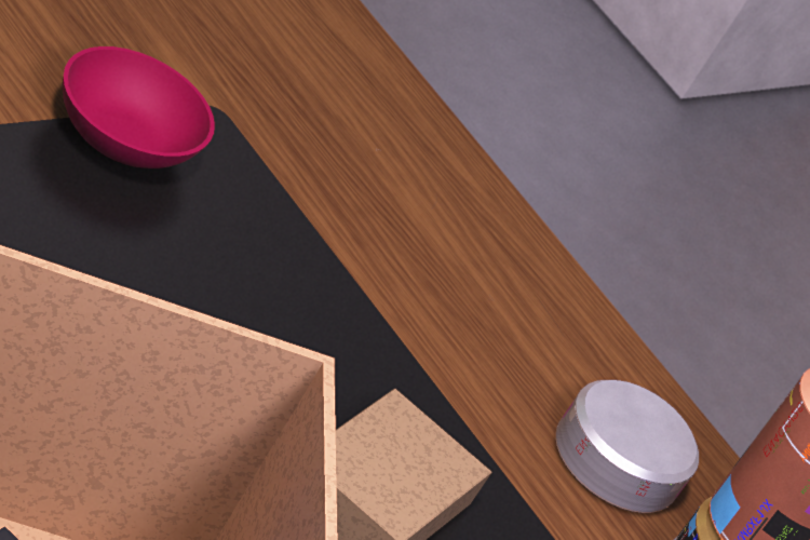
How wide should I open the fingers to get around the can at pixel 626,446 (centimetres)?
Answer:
8 cm
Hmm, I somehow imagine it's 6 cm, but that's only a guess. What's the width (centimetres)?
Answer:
8 cm
